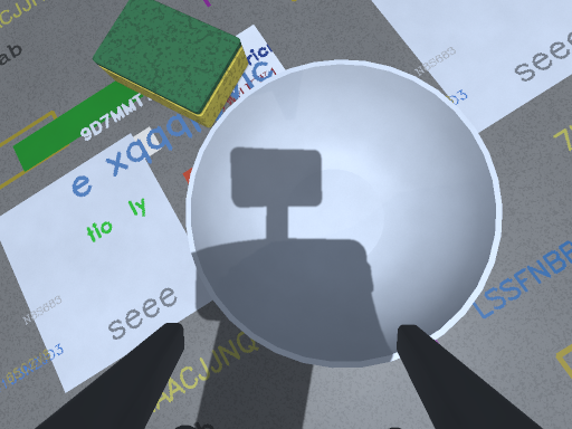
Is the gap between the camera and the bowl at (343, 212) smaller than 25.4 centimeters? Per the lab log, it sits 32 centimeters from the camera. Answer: no
